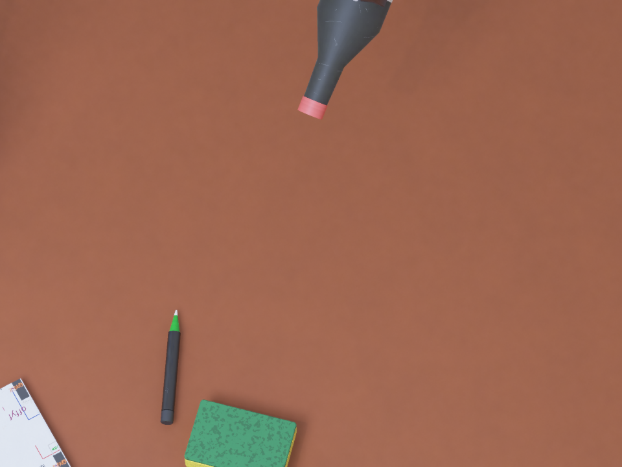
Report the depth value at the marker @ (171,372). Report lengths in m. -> 2.48
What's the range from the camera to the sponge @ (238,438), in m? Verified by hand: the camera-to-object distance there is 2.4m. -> 2.4
